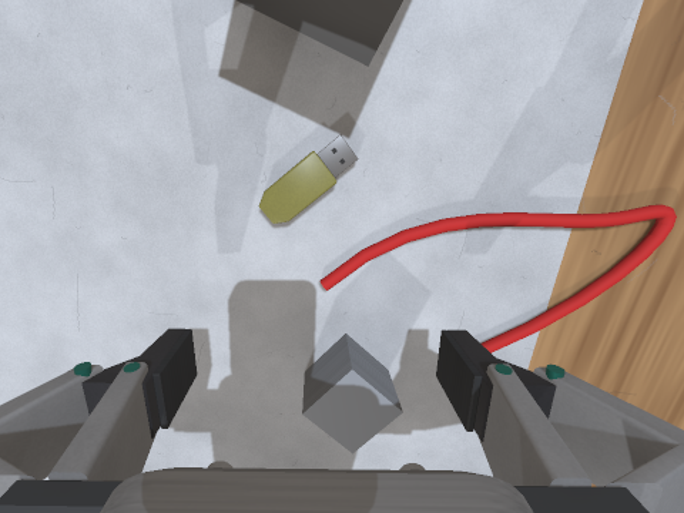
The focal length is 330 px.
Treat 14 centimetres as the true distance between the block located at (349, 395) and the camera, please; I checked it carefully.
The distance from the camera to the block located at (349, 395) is 14 centimetres.
